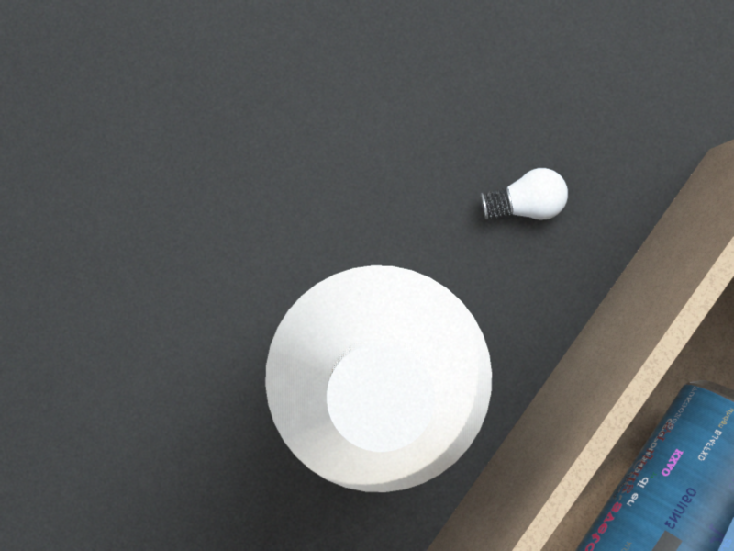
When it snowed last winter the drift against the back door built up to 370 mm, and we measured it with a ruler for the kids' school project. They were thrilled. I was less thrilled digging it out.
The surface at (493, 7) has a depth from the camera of 842 mm.
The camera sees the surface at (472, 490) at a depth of 826 mm.
